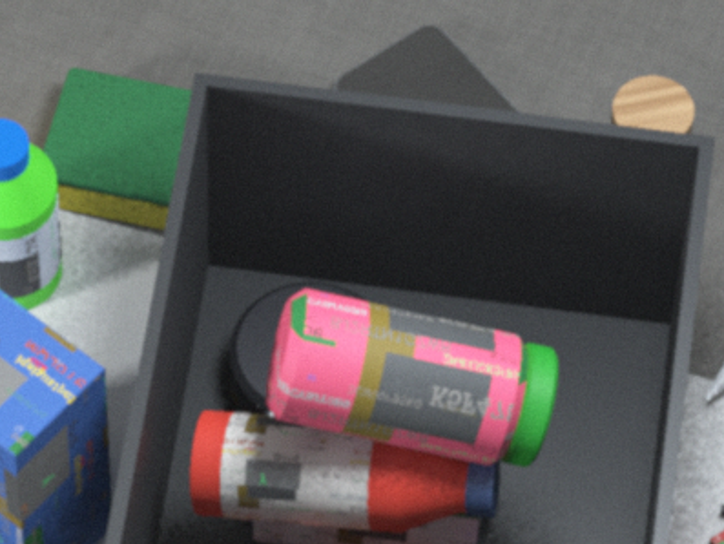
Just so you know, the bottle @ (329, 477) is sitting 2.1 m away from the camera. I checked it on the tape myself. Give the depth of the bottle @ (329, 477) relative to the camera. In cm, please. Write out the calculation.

Depth = 210.0 cm (your figure)
Answer: 210.0 cm
